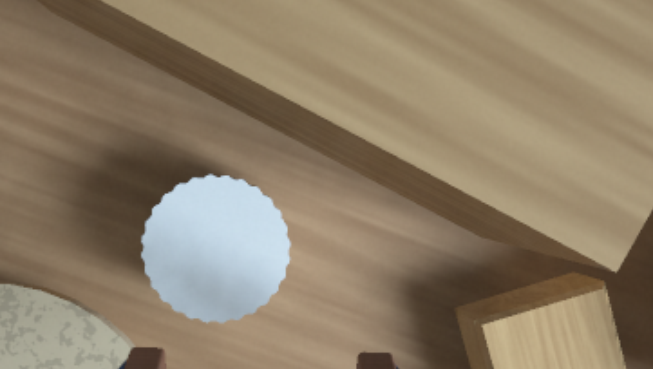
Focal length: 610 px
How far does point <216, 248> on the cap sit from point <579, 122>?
about 3 inches
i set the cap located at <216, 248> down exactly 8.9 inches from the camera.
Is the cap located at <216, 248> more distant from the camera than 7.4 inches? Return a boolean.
true
